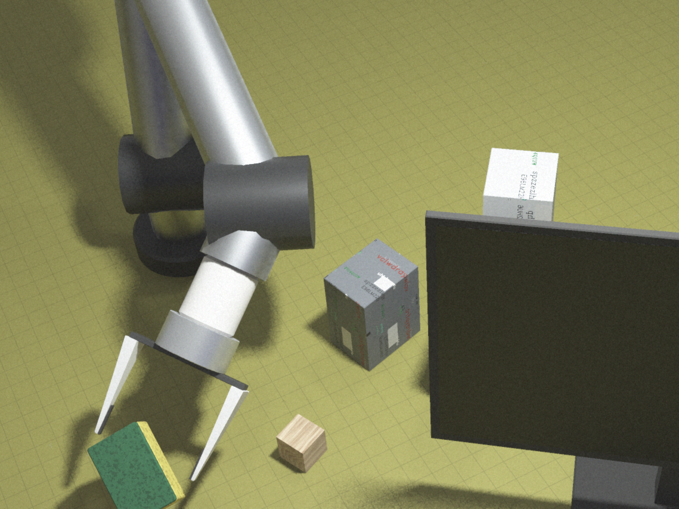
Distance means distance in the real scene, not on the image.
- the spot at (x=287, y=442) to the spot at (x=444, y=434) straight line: 181 millimetres.
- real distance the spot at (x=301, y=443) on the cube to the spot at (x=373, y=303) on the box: 170 millimetres.
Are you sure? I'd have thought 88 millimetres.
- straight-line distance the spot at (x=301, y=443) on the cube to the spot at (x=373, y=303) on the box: 170 millimetres.
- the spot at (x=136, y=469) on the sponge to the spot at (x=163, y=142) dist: 402 millimetres.
